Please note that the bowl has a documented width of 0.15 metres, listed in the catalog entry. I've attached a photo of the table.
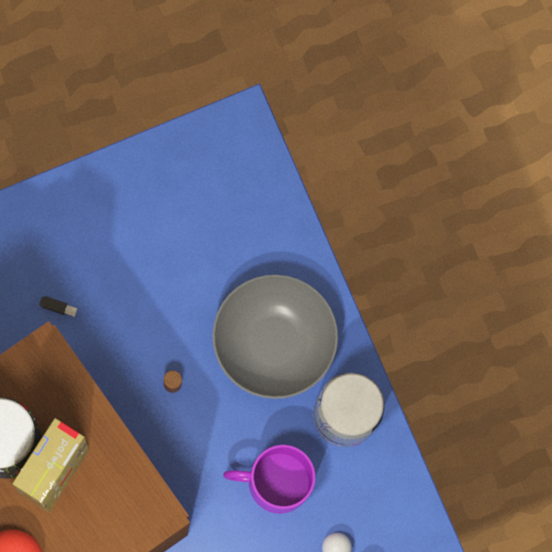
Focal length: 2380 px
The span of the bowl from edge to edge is 0.15 metres.
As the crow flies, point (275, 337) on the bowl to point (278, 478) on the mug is 0.17 metres.
